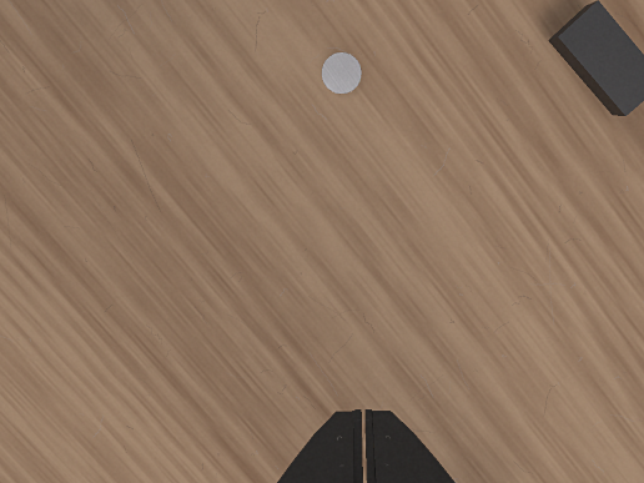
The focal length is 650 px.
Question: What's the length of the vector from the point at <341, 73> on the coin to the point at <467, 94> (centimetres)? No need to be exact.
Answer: Close to 6 cm.

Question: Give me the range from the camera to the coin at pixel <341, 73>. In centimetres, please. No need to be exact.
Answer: The coin at pixel <341, 73> sits about 32 cm away.

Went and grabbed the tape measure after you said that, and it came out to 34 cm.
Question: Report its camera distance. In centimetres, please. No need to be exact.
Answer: It's 34 cm away.

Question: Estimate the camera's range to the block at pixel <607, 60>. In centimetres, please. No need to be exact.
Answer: The depth is 31 cm.

